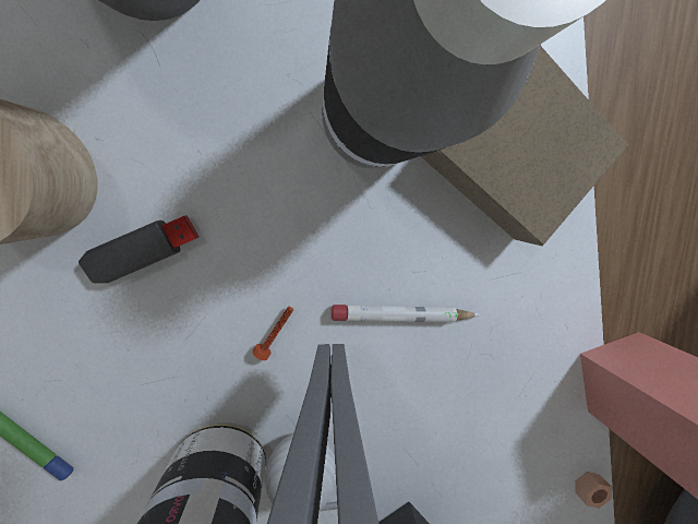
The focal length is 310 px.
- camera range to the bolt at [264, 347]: 16.7 centimetres
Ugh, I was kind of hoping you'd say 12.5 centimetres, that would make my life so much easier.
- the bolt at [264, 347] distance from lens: 16.7 centimetres
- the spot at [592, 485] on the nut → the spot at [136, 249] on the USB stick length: 32.6 centimetres
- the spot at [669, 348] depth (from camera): 18.2 centimetres
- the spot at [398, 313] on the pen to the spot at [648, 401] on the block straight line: 13.7 centimetres
